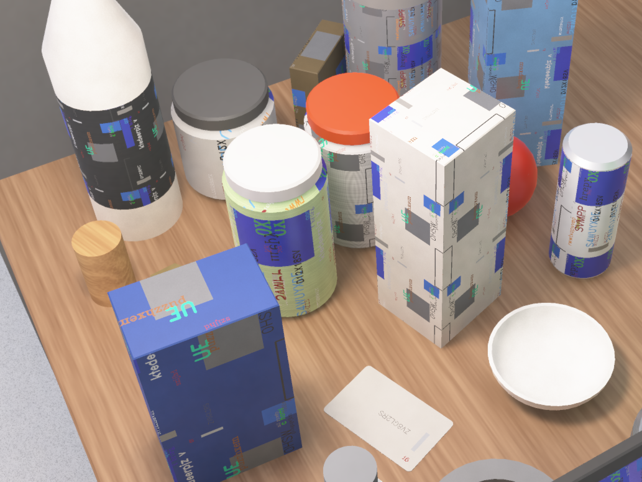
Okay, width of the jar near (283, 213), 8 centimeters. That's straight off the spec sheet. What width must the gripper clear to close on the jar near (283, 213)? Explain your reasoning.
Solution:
Real size ≈ 8.0 cm, as given
So the width is 8.0 cm.
